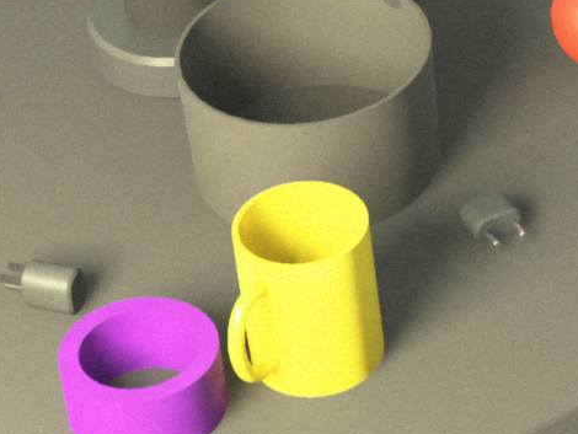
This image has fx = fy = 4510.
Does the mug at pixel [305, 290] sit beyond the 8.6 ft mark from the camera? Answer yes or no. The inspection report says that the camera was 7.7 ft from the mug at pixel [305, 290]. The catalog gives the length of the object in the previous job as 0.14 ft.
no
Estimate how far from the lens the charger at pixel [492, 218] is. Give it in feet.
8.1
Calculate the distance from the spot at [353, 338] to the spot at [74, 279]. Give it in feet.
0.6
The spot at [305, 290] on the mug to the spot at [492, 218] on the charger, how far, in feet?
0.5
